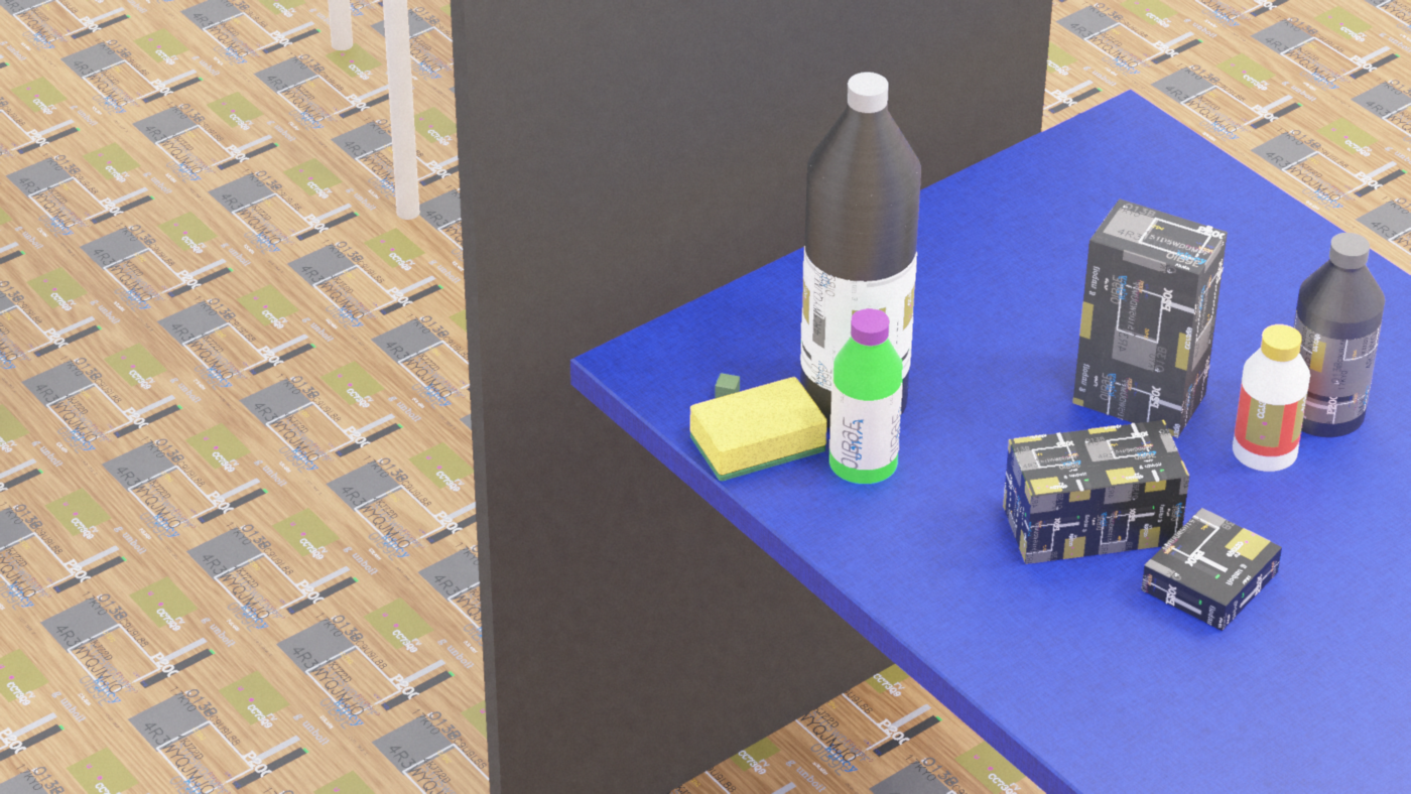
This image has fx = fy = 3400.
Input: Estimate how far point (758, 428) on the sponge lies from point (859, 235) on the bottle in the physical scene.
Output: 0.19 m.
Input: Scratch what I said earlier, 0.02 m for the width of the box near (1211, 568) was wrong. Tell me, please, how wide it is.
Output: 0.08 m.
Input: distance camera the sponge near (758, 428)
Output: 2.69 m.
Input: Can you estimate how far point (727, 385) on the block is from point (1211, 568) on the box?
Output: 0.43 m.
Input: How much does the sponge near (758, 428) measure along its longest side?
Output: 0.1 m.
